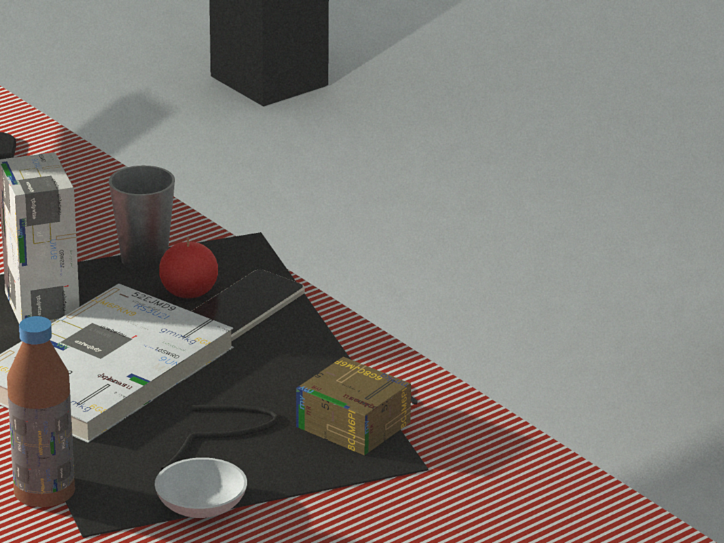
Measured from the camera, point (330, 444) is 267 cm away.
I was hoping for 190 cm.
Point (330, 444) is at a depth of 267 cm.
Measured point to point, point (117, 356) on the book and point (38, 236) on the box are 16 cm apart.
